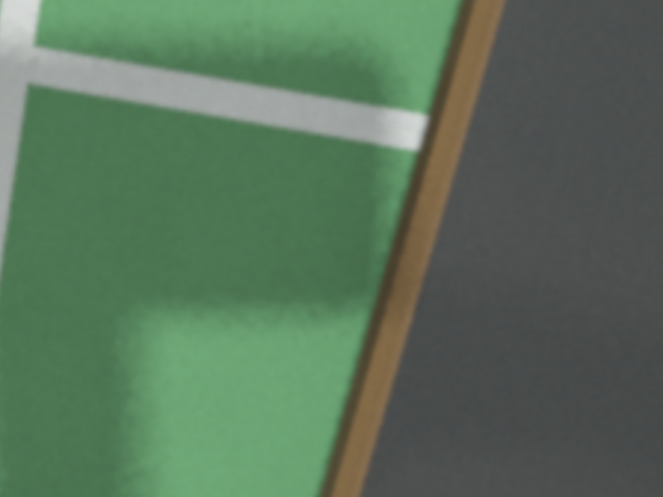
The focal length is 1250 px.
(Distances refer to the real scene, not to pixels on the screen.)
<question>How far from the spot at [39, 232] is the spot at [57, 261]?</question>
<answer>I get 0.3 centimetres.</answer>
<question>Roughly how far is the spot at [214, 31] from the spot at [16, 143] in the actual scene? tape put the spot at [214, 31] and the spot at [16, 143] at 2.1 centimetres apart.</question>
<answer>It's 2.1 centimetres.</answer>
